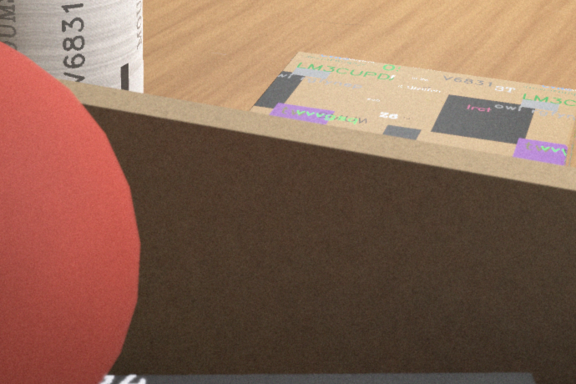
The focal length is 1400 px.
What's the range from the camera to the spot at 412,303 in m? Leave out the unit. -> 0.315
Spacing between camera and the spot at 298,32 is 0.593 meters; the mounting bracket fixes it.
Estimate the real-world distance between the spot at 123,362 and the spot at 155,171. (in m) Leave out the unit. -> 0.054
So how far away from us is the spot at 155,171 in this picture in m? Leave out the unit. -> 0.319
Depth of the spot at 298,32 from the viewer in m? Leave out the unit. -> 0.593
